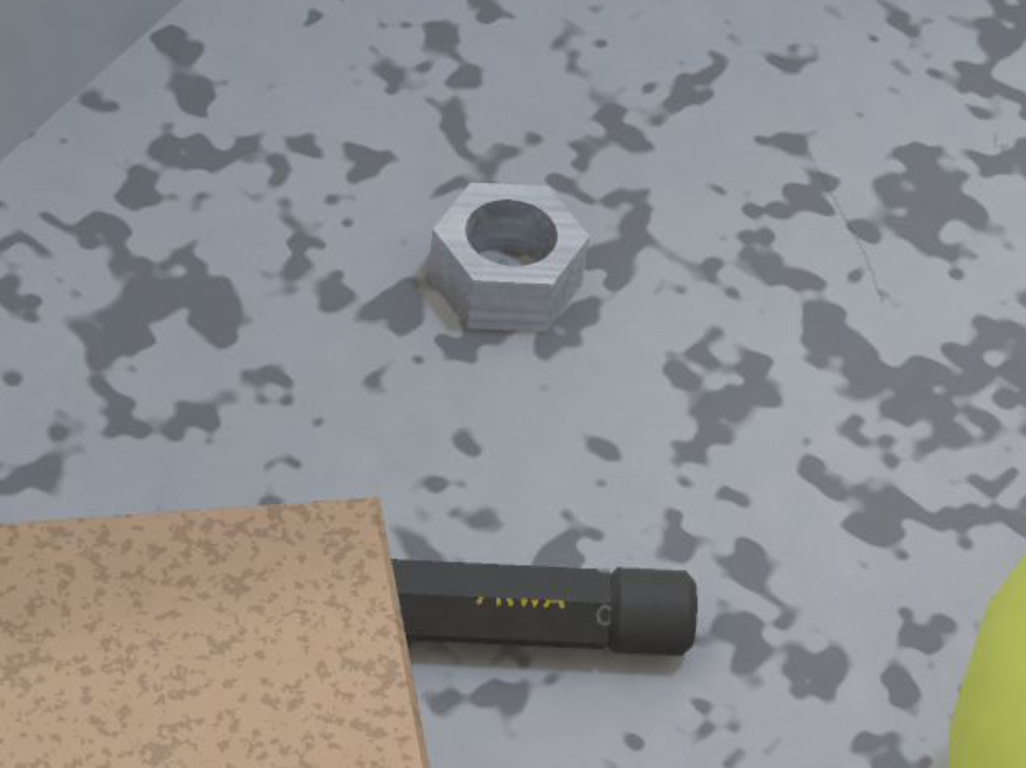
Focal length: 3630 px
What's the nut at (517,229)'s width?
18 mm.
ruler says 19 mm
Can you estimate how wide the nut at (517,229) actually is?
19 mm.
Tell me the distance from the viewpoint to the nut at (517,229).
453 mm.
